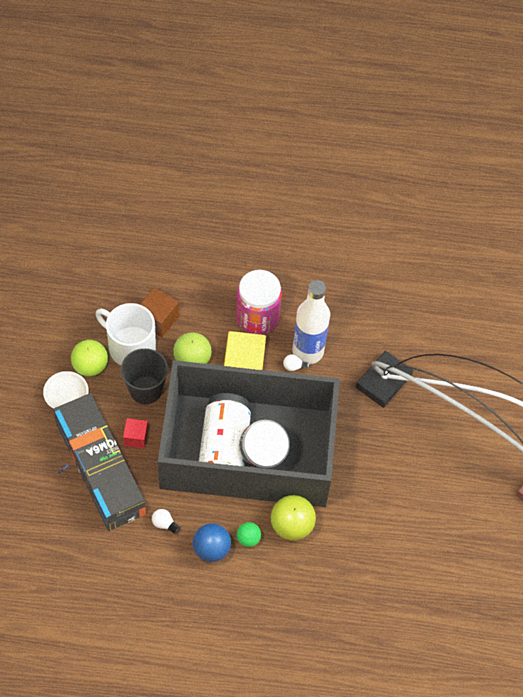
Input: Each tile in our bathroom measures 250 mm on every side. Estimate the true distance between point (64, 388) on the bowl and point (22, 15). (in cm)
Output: 91 centimeters
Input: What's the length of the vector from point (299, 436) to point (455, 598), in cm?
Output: 40 centimeters
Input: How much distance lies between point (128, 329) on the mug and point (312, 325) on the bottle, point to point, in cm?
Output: 37 centimeters
